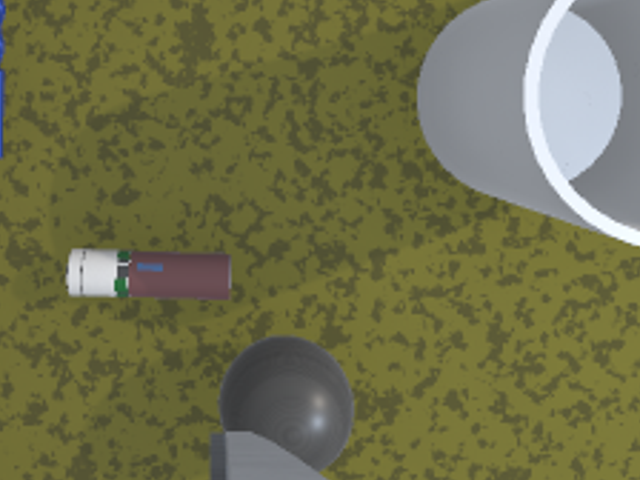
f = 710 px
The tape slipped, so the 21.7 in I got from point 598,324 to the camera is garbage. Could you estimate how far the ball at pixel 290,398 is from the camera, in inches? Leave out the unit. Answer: 8
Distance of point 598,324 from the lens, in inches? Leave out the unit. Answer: 9.9
